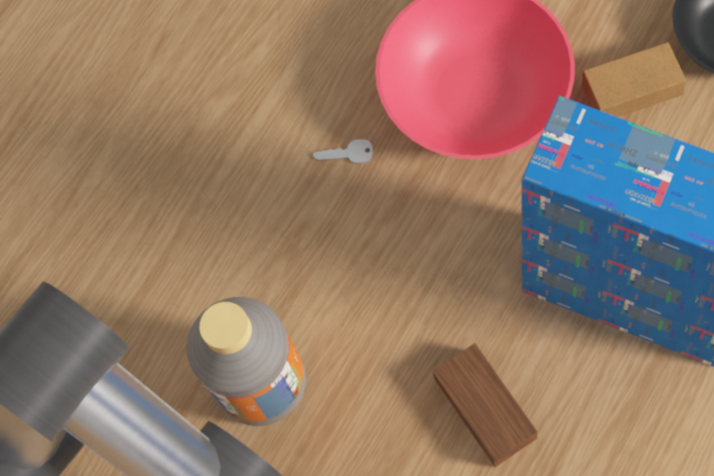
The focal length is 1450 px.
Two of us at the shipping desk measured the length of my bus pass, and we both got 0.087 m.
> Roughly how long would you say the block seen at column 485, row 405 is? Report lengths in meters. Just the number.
0.079
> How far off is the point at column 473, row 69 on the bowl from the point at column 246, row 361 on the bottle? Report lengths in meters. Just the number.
0.315
